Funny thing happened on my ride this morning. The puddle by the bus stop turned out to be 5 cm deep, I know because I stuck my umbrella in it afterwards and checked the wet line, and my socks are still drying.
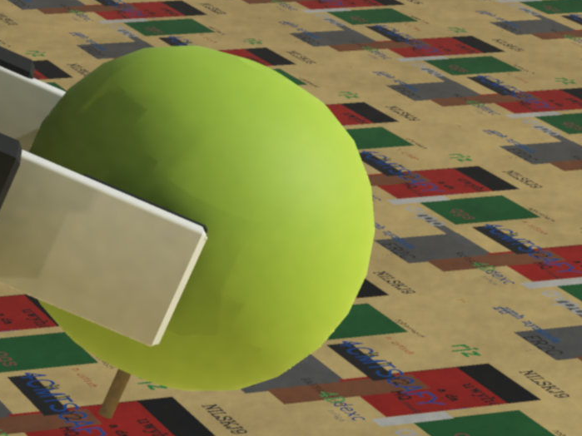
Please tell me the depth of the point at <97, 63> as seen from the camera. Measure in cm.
Approximately 195.5 cm.
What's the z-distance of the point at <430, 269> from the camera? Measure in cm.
Its depth is about 152.5 cm.
